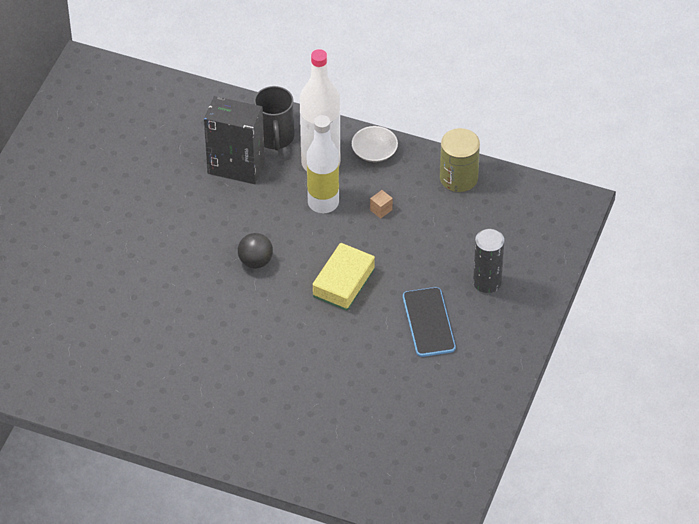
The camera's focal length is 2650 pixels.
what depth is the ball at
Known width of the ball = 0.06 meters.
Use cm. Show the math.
Actual size ≈ 6.0 cm, as given
Edge pixels: (237, 250), (272, 250)
Size in pixels = 272 - 237 = 35 px
Distance from the camera = focal length * actual size / size in pixels = 2650 * 6.0 / 35 = 454.3 cm
